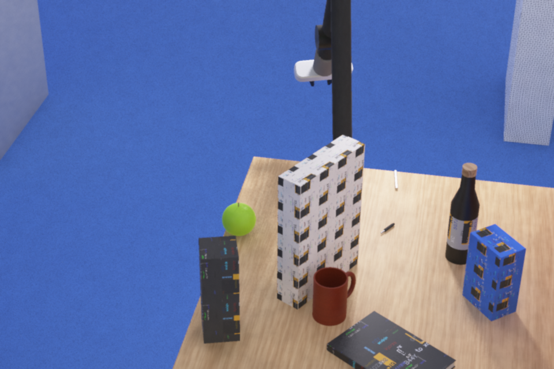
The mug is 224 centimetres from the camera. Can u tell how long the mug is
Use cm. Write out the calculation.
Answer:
Distance = 224.0 cm (given)
Endpoints: (332, 325), (335, 267)
Apparent span = sqrt((335 - 332)^2 + (325 - 267)^2) = 58 px
Focal length: about 1120 px
Actual span = distance * apparent span / focal length = 224.0 * 58 / 1120 = 11.6 cm
